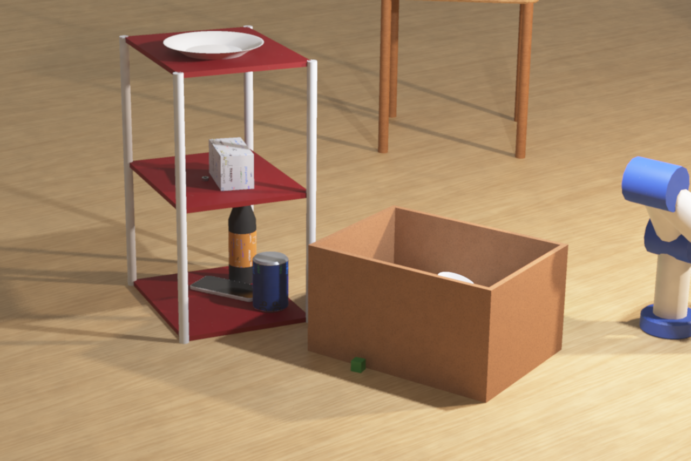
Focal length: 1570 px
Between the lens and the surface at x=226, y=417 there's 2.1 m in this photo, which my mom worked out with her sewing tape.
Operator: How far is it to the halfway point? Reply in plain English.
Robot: That comes to 1.05 m.
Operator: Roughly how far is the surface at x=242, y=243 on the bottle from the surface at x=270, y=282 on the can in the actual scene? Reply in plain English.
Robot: I get 0.13 m.
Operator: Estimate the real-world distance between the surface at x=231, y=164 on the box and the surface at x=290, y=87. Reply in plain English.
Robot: It comes to 1.48 m.
